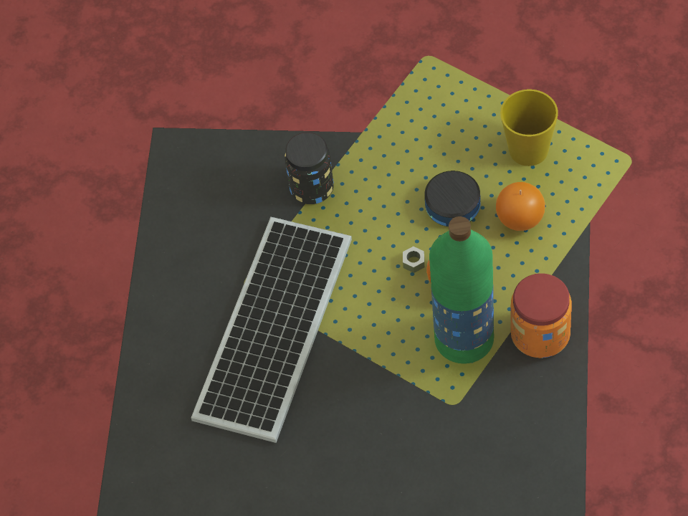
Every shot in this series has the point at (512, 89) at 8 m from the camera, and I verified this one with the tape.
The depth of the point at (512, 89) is 8 m.
